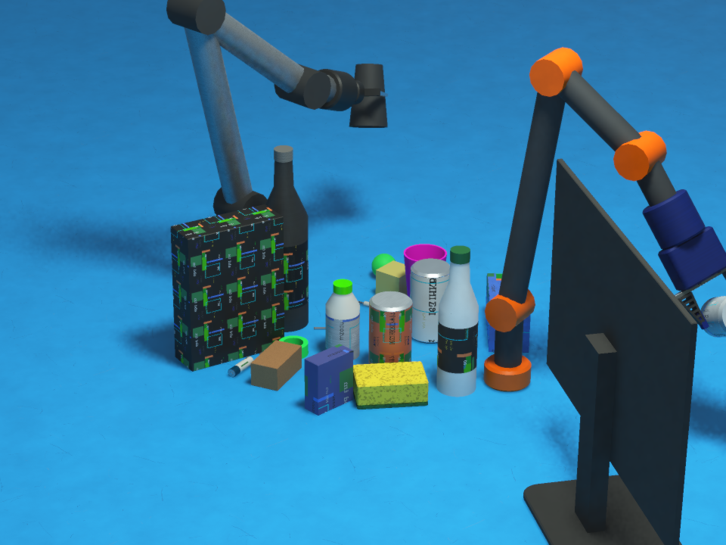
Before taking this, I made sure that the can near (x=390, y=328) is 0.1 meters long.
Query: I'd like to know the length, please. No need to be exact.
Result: 0.1 meters
